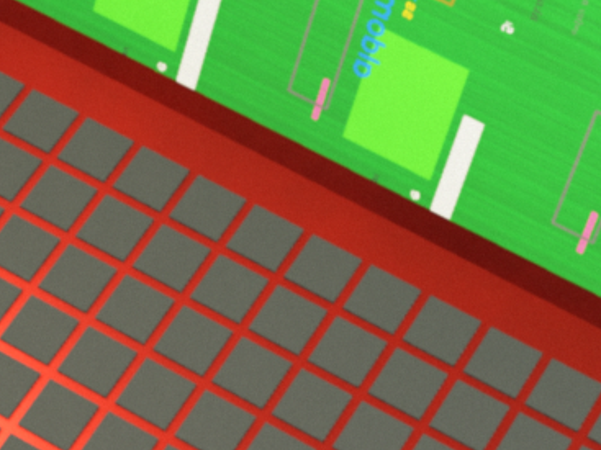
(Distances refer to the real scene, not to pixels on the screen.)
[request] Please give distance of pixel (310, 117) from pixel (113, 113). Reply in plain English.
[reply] approx 60 mm
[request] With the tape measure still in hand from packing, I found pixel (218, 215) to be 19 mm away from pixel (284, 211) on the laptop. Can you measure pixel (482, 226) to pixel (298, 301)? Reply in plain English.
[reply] It comes to 56 mm.
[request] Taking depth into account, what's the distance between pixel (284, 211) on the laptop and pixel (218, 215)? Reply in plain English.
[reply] It comes to 19 mm.
